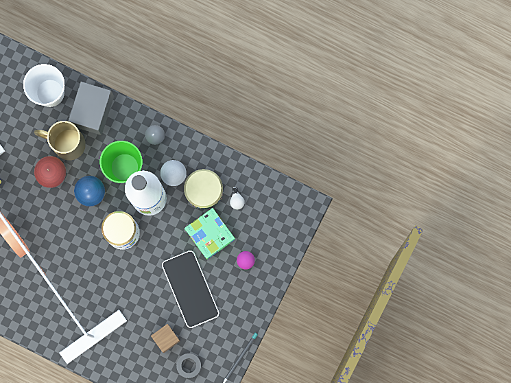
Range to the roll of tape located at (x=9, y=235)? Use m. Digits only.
4.15

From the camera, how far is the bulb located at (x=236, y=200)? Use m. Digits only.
4.27

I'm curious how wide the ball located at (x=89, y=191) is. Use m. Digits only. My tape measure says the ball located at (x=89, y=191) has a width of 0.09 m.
0.09

